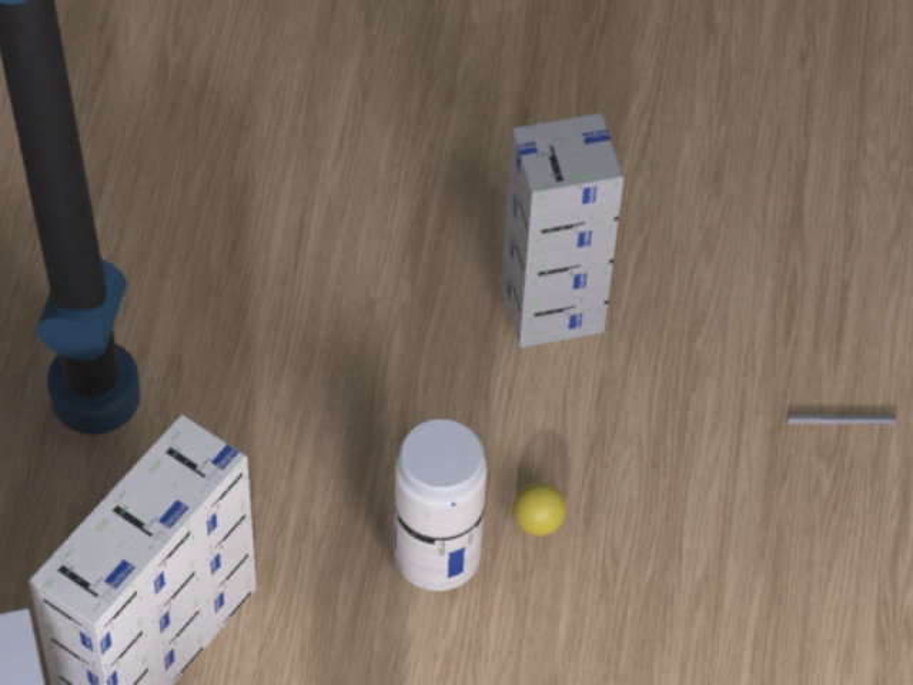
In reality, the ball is 0.04 m wide.
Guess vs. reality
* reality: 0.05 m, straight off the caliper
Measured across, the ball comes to 0.05 m.
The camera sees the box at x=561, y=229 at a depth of 2.75 m.
